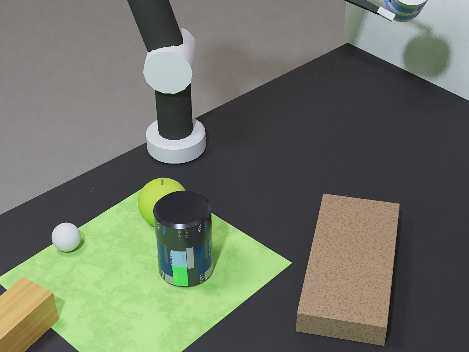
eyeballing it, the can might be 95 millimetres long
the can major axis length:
126 millimetres
